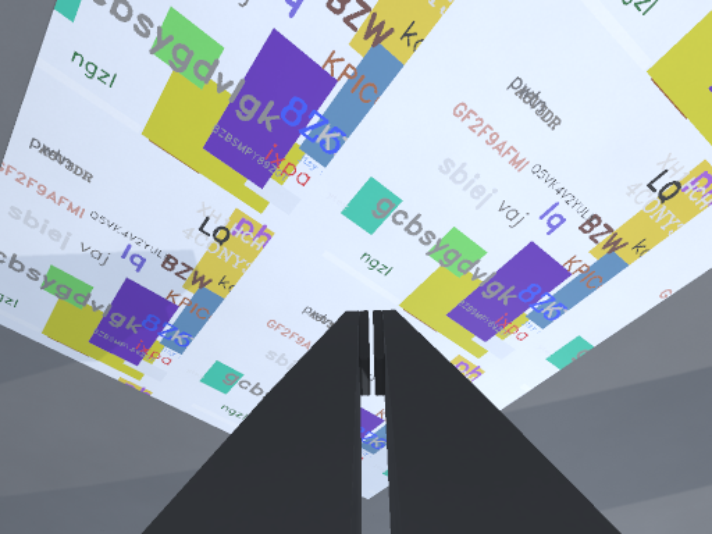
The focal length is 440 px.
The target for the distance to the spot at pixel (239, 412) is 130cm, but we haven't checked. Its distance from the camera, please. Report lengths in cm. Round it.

Roughly 20cm.

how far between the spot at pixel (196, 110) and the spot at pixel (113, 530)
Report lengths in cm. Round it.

I get 27cm.

